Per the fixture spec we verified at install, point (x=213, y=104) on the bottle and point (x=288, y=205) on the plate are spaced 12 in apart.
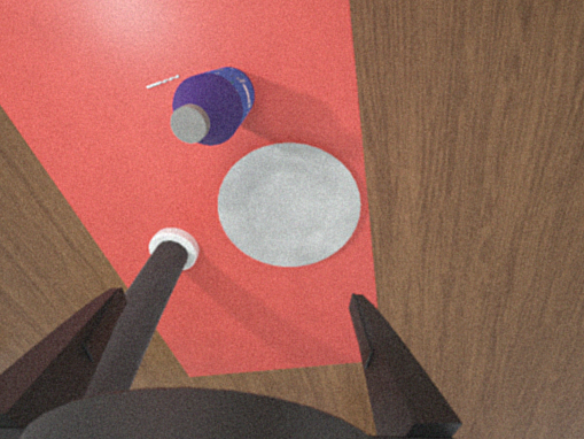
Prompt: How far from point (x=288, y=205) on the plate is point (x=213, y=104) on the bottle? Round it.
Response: 12 in

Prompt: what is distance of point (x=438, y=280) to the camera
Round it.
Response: 78 in

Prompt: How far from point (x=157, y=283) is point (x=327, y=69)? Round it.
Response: 19 in

